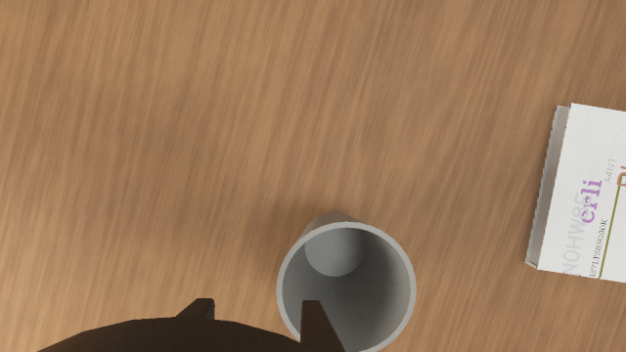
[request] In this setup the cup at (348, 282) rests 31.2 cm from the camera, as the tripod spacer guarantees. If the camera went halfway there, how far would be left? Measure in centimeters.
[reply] 15.6
